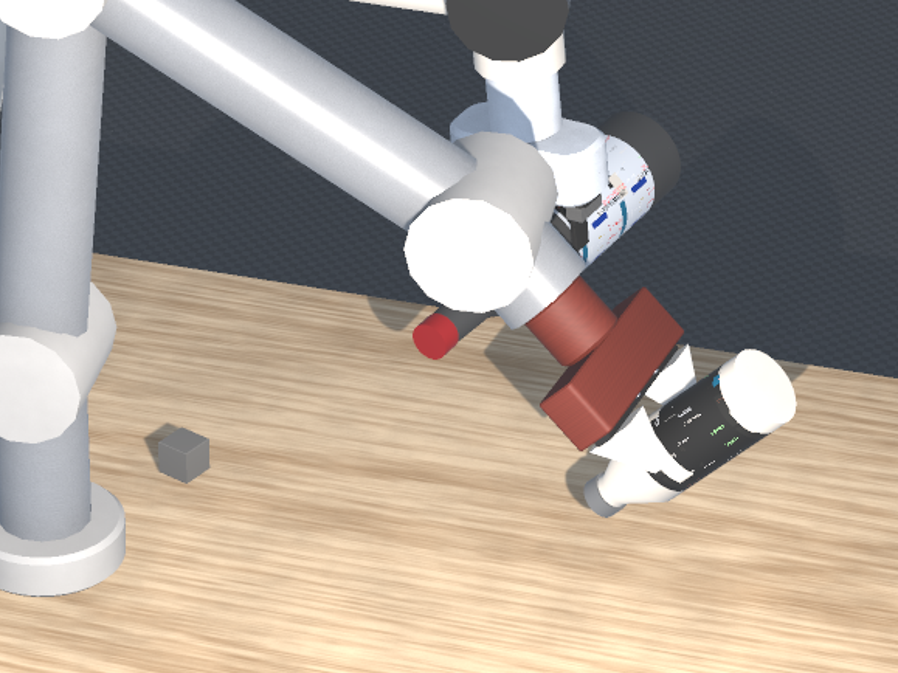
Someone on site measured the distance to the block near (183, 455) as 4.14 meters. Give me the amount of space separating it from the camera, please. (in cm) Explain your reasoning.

Distance = 414.0 cm (your figure)
There's nothing to calculate: the depth is 414.0 cm.
